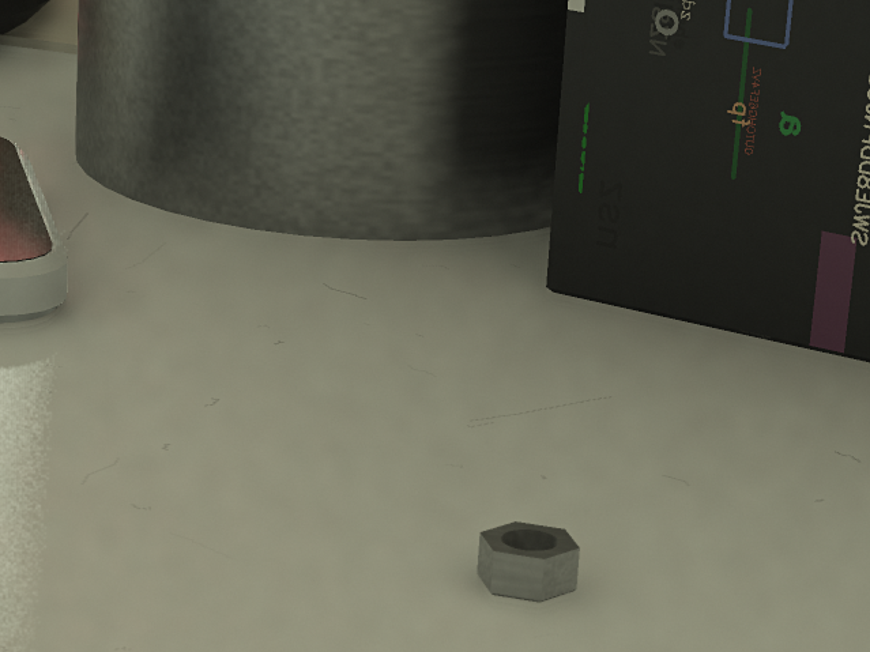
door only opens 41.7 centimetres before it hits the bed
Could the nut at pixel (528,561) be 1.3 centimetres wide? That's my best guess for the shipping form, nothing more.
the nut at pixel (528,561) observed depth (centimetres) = 34.3
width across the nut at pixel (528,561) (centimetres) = 1.1
